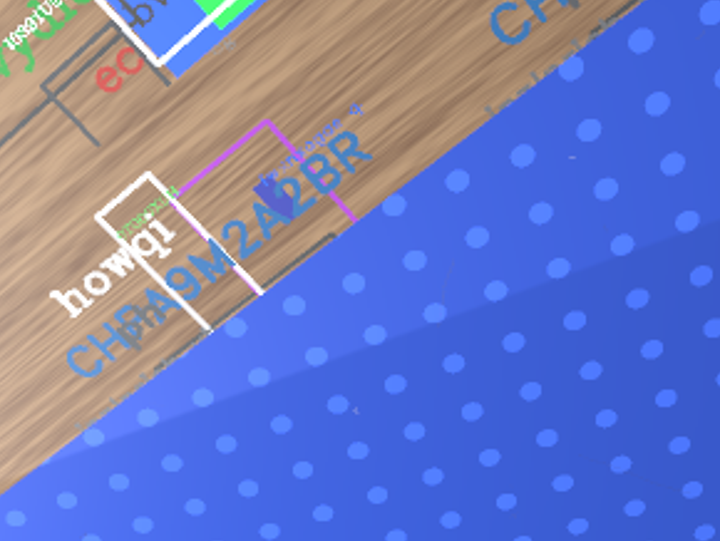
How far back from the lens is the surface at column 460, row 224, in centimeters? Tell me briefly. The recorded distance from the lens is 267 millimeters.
Depth: 26.7 cm.

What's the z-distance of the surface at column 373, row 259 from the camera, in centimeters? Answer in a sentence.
The depth is 26.8 cm.

